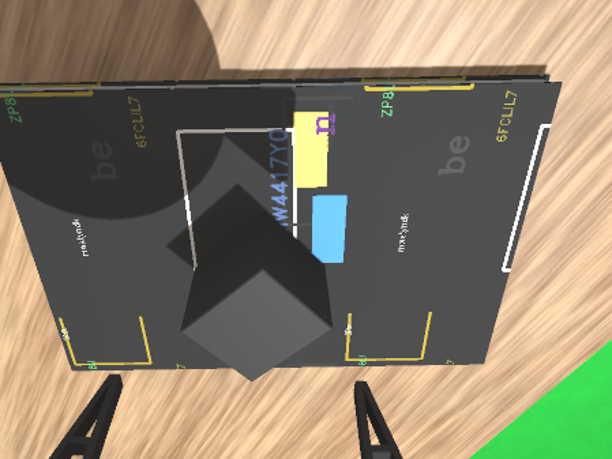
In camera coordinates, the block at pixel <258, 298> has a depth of 6.8 inches.
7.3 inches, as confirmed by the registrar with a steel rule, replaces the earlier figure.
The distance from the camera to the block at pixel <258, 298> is 7.3 inches.
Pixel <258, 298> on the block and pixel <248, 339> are 0.8 inches apart.
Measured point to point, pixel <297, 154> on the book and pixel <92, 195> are 3.4 inches apart.
